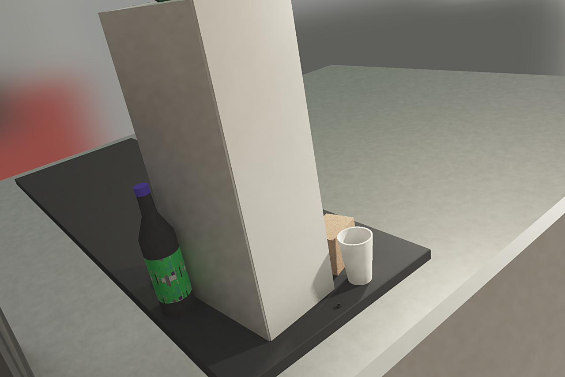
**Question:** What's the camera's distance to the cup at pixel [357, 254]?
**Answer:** 1.001m

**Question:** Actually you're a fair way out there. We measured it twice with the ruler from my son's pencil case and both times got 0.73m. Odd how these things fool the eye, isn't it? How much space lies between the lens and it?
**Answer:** 0.73m

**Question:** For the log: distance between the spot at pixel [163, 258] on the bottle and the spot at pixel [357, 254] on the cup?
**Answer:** 0.29m

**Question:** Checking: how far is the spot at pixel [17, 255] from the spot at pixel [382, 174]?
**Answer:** 1.828m

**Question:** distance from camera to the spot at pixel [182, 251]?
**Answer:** 0.77m

